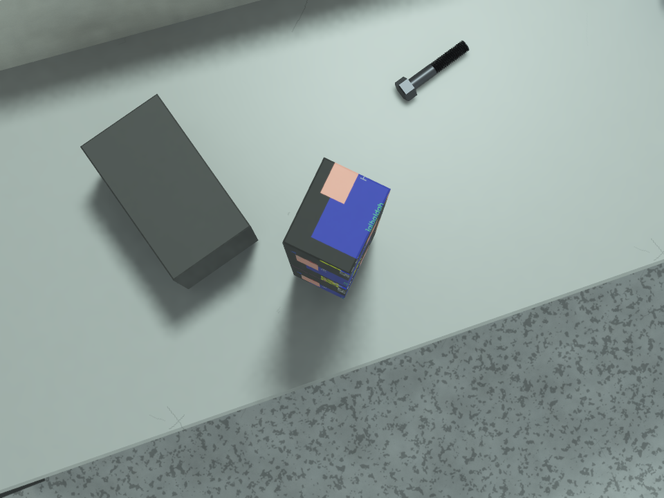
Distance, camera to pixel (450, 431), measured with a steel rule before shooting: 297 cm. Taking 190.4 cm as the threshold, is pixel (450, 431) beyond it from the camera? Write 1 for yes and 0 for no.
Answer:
1
